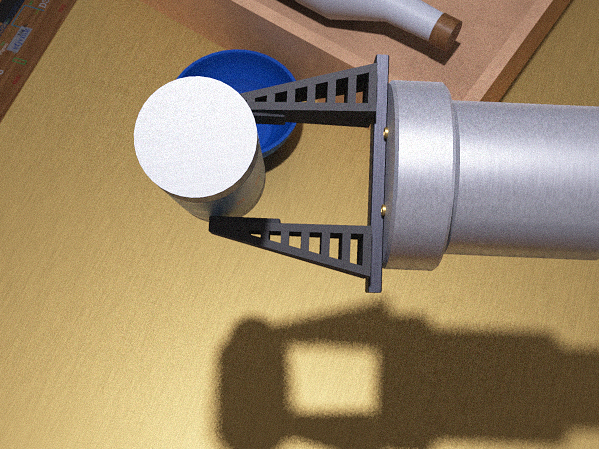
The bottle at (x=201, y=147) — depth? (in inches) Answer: 11.8
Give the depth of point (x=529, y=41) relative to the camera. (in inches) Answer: 28.7
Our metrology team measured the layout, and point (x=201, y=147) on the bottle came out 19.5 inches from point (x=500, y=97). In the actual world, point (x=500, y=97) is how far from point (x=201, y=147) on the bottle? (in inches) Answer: 19.5
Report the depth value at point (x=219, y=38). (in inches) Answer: 29.5
